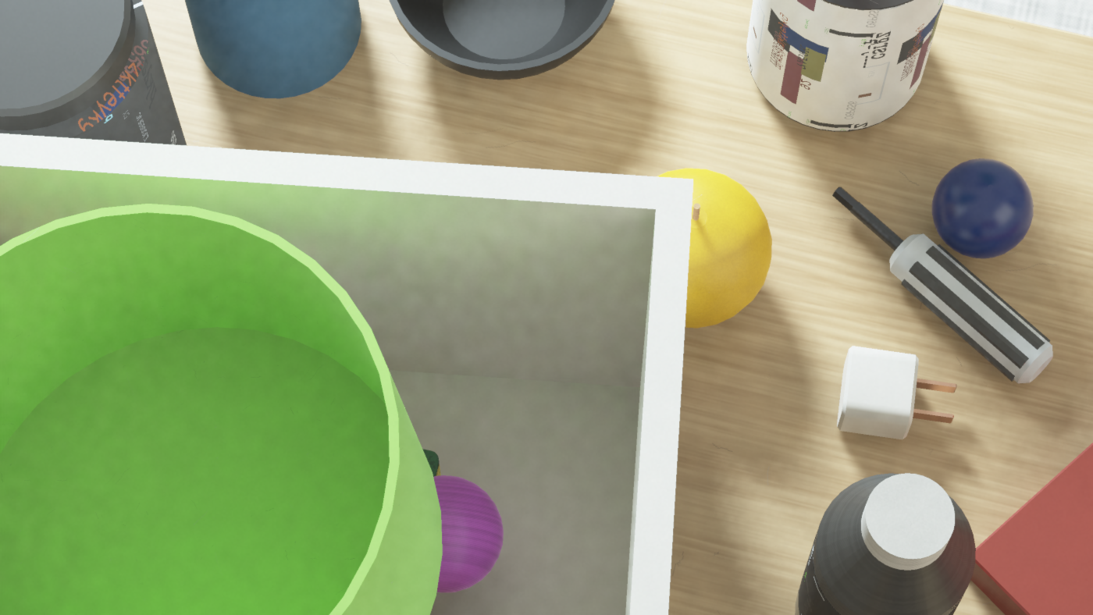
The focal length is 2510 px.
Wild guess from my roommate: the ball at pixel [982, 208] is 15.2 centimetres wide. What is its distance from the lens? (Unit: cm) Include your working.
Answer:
Actual size ≈ 3.9 cm
Edges: (946, 244), (1018, 172)
Apparent size = sqrt((1018 - 946)^2 + (244 - 172)^2) = 102 px
Depth = focal length * actual size / apparent size = 2510 * 3.9 / 102 = 96.0 cm
